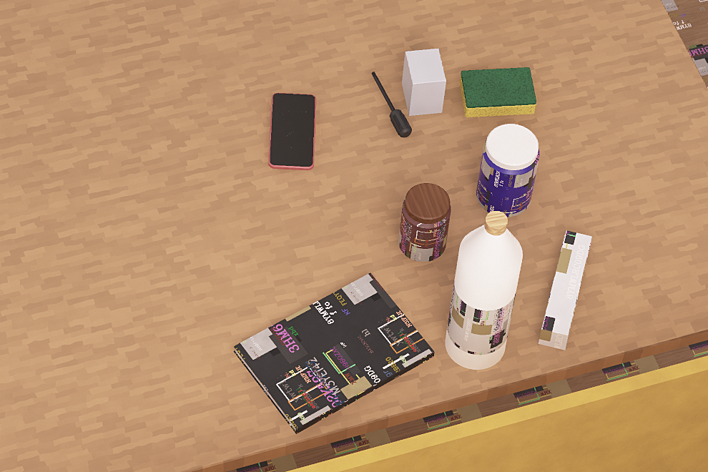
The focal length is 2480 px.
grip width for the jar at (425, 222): 0.07 m
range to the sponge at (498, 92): 3.84 m
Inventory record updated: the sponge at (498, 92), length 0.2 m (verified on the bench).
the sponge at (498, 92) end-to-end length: 0.2 m
